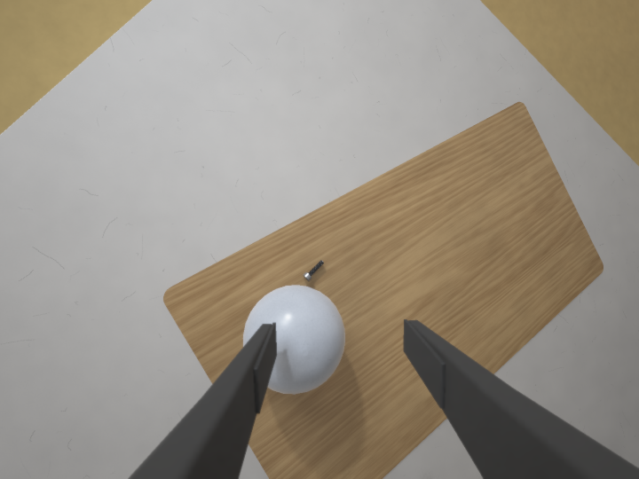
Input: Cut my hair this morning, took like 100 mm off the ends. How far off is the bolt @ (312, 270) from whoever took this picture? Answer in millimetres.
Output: 207
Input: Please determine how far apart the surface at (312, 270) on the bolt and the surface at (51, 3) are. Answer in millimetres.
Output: 1370
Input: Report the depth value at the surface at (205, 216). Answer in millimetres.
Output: 196
